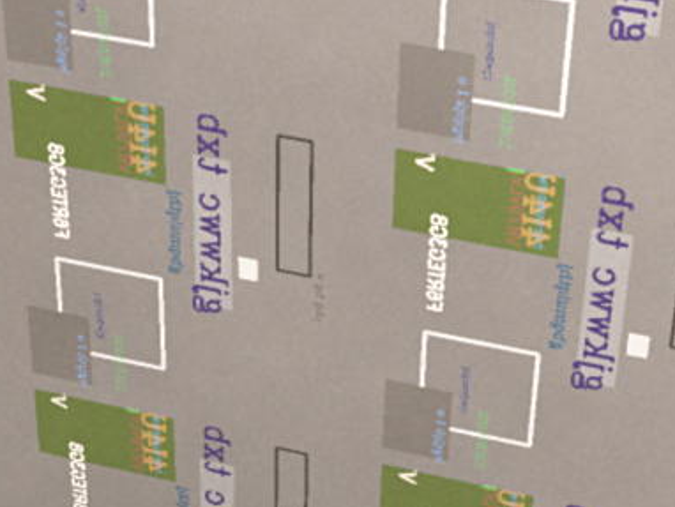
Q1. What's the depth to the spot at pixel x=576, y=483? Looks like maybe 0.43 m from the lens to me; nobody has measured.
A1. 0.454 m

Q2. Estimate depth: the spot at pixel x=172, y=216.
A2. 0.445 m

